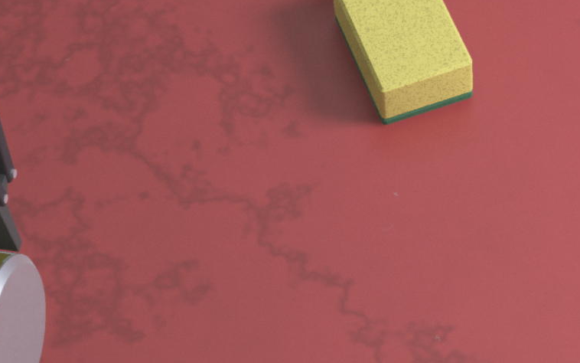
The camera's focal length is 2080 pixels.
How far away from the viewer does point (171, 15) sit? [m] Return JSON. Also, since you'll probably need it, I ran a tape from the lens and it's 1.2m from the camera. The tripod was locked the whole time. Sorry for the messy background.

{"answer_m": 1.2}

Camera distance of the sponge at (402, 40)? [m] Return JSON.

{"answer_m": 1.14}

